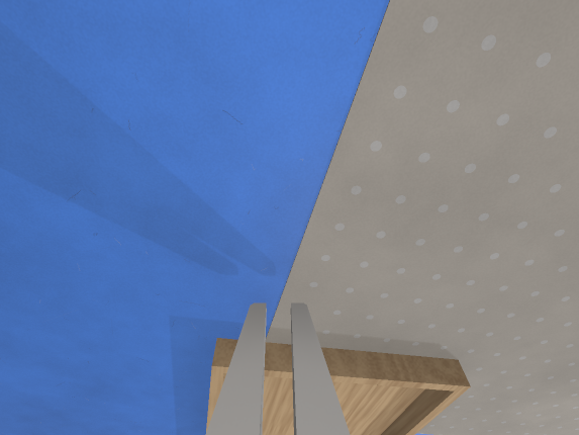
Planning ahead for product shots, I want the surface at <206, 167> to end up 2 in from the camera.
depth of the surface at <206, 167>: 4 in
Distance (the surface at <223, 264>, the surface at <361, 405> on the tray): 6 in
